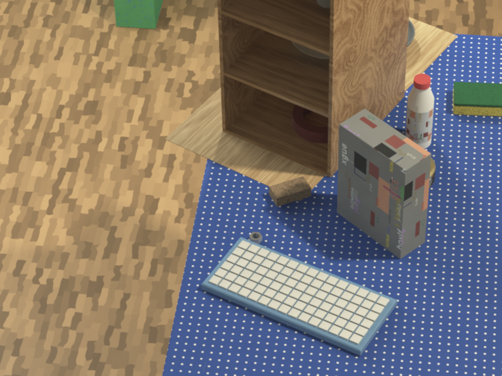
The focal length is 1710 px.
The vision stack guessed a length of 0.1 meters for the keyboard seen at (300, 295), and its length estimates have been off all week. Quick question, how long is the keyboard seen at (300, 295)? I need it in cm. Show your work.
Distance ~ 284.4 cm
Opposite edges: (220, 261), (379, 328)
Size in the image = sqrt((379 - 220)**2 + (328 - 261)**2) = 173 px
Physical size = distance * size in the image / focal length = 284.4 * 173 / 1710 = 28.8 cm
